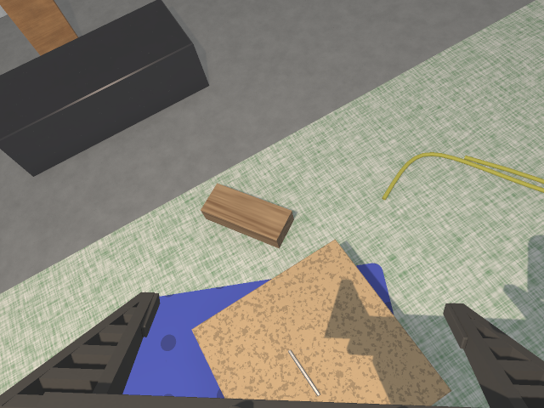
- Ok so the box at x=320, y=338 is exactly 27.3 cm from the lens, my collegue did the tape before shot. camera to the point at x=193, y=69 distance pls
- 112.9 cm
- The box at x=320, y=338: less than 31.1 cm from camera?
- yes
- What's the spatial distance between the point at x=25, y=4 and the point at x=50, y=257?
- 69.8 cm
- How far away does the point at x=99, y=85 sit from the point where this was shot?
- 104.5 cm
